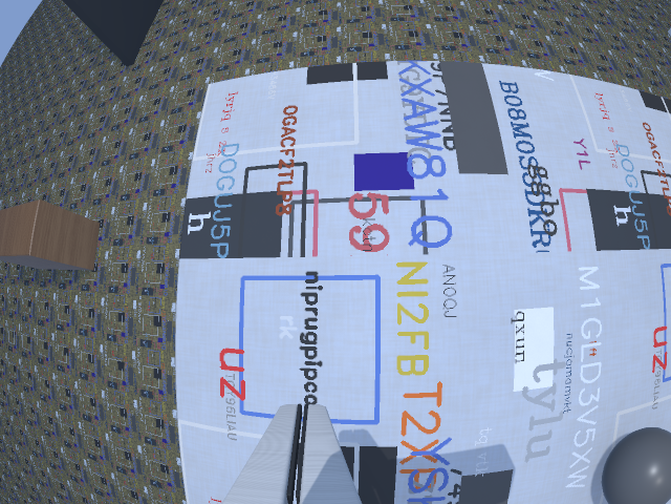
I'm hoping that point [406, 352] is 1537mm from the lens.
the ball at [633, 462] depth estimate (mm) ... 99
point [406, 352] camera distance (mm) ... 168
